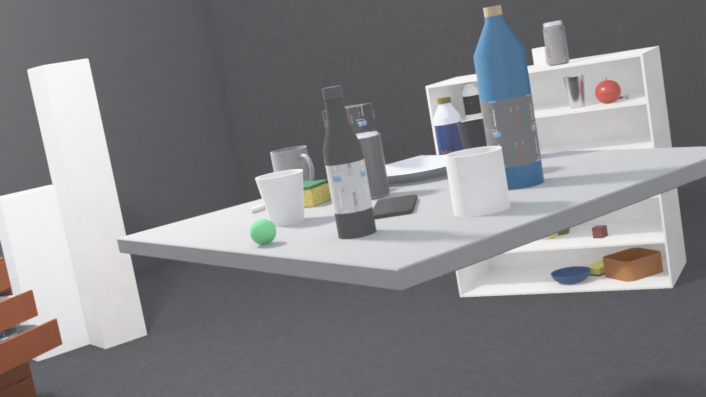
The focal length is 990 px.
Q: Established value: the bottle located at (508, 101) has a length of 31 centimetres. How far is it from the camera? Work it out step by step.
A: Actual size ≈ 31.0 cm (as stated)
Opposite edges: (492, 6), (520, 188)
Size in the image = √((520 − 492)² + (188 − 6)²) = 184 px
Depth = focal length × actual size ÷ size in the image = 990 × 31.0 ÷ 184 = 166.8 cm
